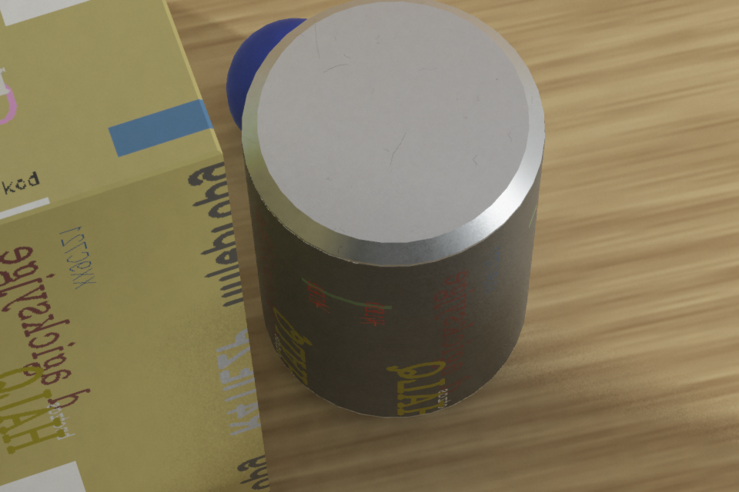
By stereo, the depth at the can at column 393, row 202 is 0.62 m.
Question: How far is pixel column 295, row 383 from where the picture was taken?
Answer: 0.719 m

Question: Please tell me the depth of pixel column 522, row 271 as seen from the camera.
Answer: 0.671 m

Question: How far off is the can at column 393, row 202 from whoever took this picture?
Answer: 0.62 m

